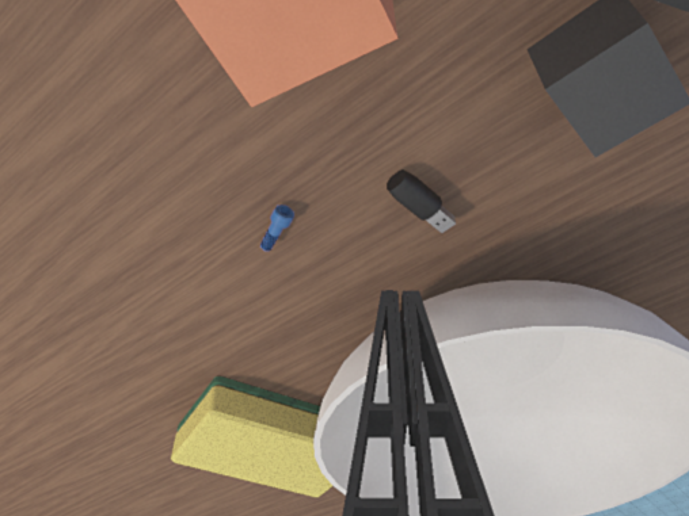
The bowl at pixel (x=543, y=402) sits 15 inches from the camera.
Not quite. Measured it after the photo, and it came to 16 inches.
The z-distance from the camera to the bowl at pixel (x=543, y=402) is 16 inches.
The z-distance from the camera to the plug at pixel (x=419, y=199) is 11 inches.
